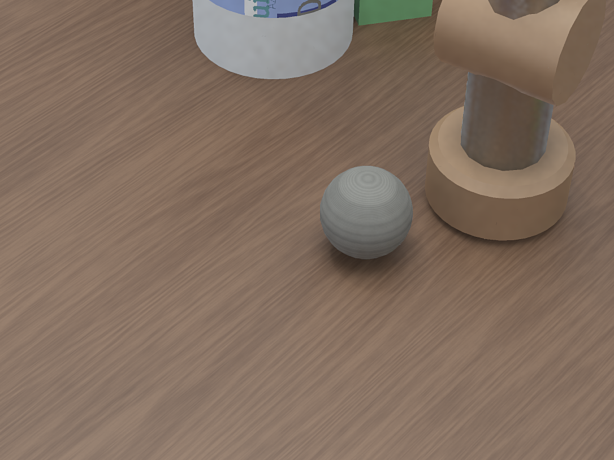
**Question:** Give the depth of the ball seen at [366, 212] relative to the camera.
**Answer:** roughly 0.618 meters

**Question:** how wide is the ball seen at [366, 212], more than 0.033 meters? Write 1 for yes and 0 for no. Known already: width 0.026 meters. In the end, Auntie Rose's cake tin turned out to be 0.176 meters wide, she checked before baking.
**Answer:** 0

